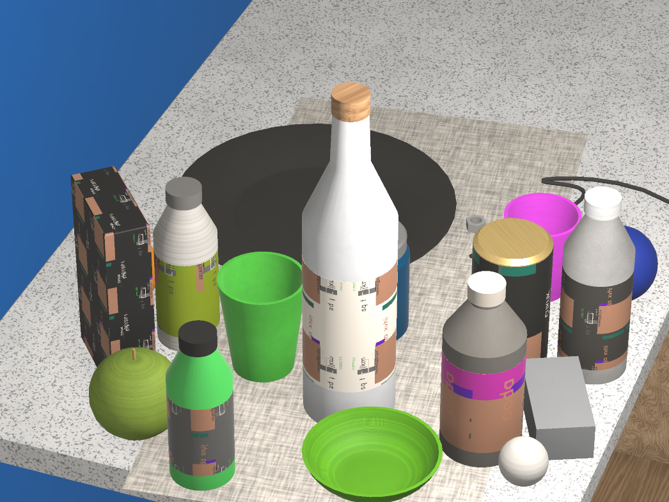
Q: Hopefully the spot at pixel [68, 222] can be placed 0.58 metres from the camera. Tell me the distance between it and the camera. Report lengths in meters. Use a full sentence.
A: Seen from the camera, the spot at pixel [68, 222] lies at a depth of 3.02 metres.
